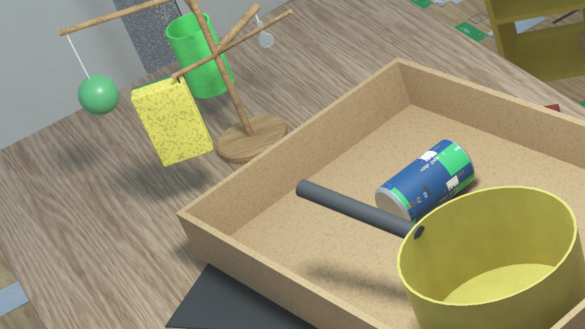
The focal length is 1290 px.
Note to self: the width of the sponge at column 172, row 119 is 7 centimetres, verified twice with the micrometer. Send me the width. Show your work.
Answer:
Physical span = 7.0 cm (given)
There's nothing to calculate: the width is 7.0 cm.
